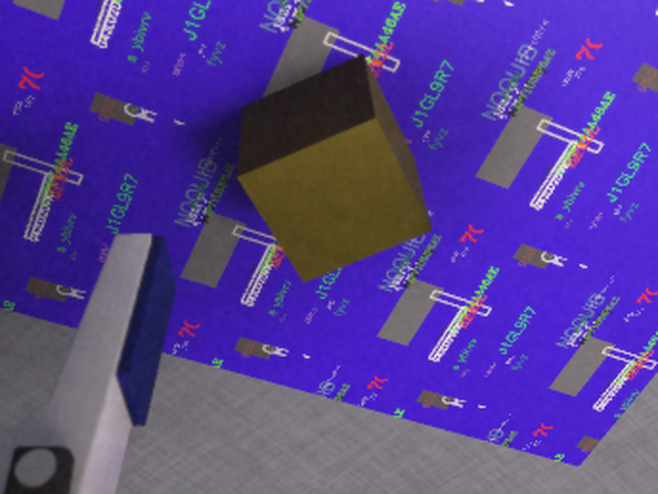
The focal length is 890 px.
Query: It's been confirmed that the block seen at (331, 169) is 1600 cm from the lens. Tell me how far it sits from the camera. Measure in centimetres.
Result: That 1600 cm doesn't fit this picture. I'd estimate 17.8 cm.
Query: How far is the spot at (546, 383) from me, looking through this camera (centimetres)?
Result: 26.1 cm
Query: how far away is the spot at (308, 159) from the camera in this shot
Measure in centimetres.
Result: 17.7 cm
